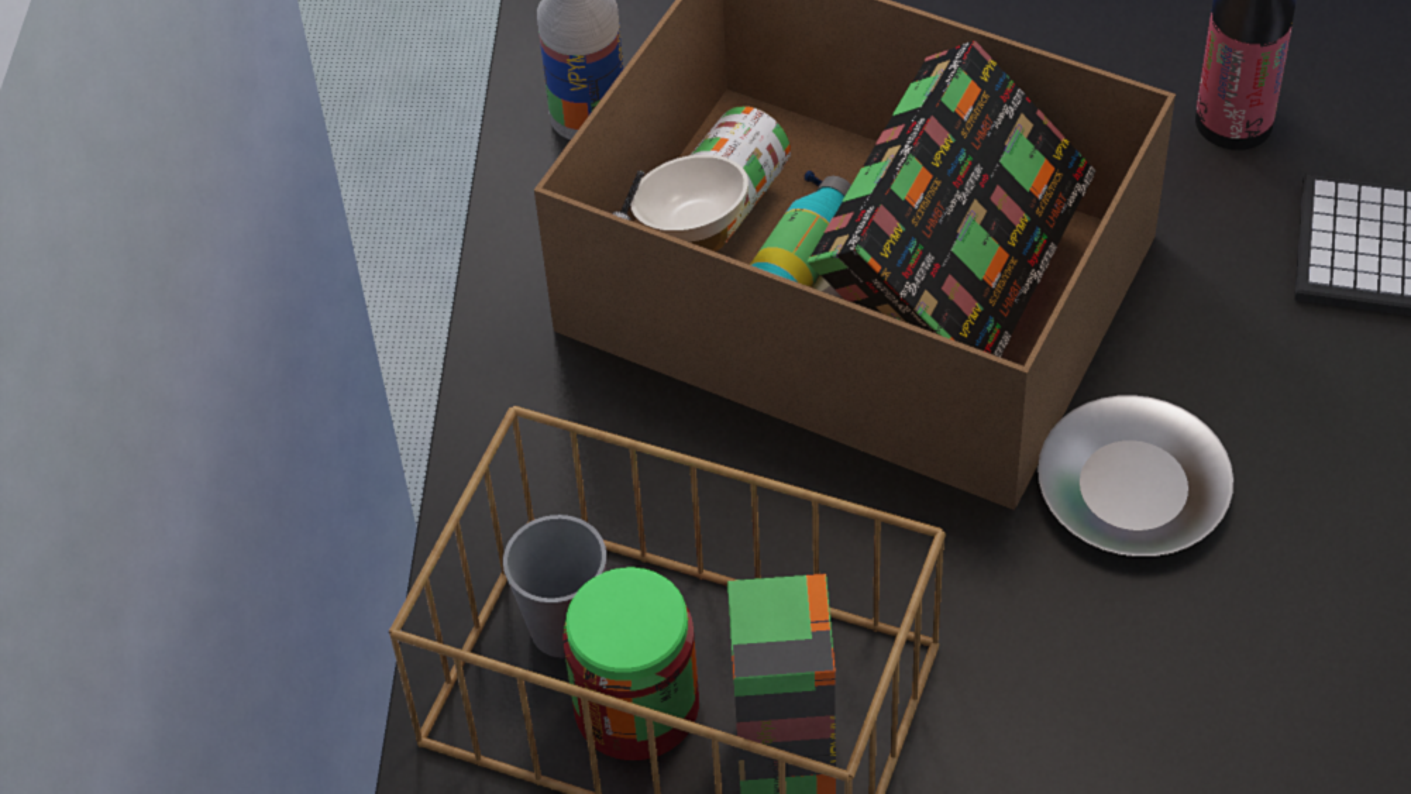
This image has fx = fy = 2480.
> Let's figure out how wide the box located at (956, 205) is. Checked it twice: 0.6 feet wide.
0.6 feet
